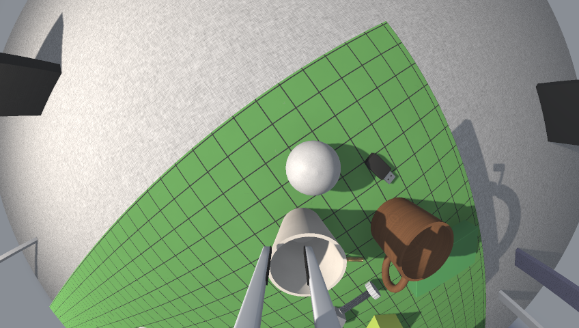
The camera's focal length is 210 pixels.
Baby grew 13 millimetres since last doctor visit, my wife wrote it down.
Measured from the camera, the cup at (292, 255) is 218 millimetres away.
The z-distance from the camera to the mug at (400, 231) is 180 millimetres.
